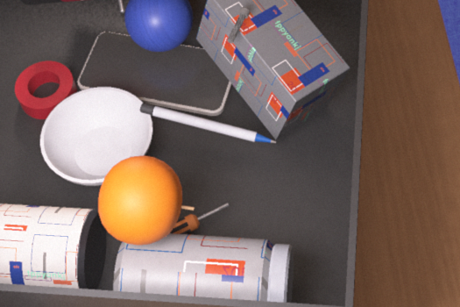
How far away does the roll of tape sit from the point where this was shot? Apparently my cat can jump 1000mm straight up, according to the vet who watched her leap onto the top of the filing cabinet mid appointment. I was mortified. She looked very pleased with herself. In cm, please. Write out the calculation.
Actual size ≈ 5.6 cm
Endpoints: (22, 105), (66, 68)
Size in pixels = √((66 - 22)² + (105 - 68)²) = 57 px
Focal length ≈ 950 px
Distance = focal length · actual size / size in pixels = 950 · 5.6 / 57 = 93.3 cm
